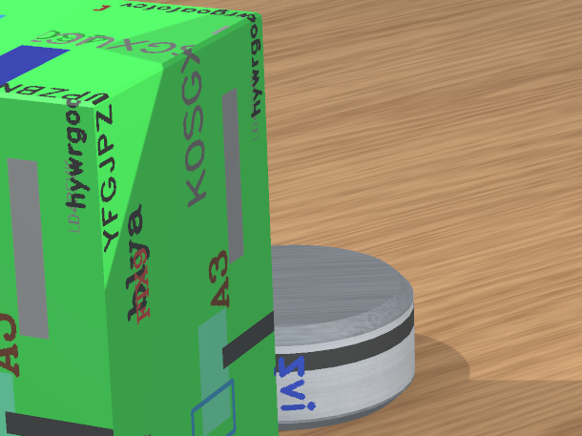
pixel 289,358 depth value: 89.1 cm
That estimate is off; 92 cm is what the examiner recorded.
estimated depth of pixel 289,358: 92 cm
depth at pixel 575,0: 143.8 cm
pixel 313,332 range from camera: 92.1 cm
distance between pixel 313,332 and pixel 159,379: 36.2 cm
